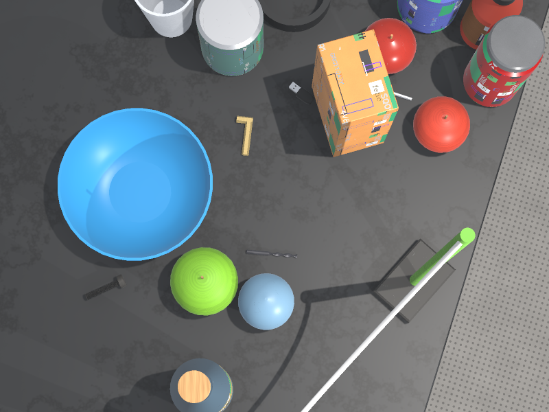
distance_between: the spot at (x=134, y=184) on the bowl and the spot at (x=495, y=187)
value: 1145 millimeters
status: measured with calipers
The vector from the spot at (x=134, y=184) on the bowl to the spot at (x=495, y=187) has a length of 1145 millimeters.
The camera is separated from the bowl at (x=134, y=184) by 1340 millimeters.
